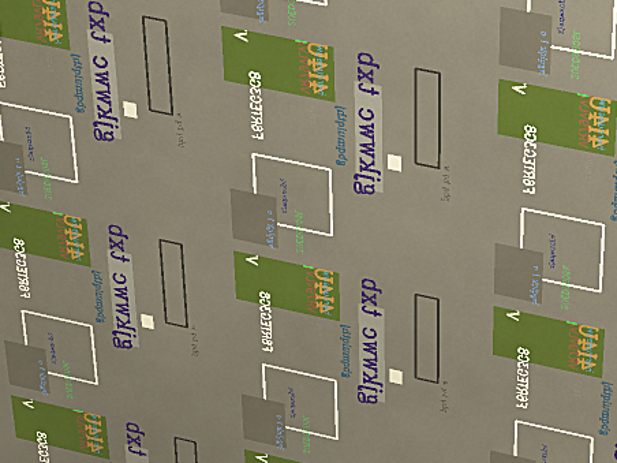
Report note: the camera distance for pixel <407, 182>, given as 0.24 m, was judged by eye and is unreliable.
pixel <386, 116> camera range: 0.737 m
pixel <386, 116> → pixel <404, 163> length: 0.015 m
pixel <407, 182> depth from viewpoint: 0.748 m
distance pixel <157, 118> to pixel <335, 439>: 0.118 m
